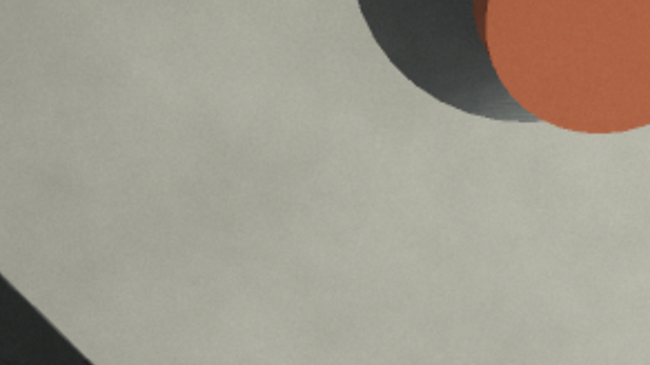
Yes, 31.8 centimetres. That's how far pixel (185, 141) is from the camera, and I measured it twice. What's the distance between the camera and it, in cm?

31.8 centimetres

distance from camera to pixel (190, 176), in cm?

32.3 centimetres

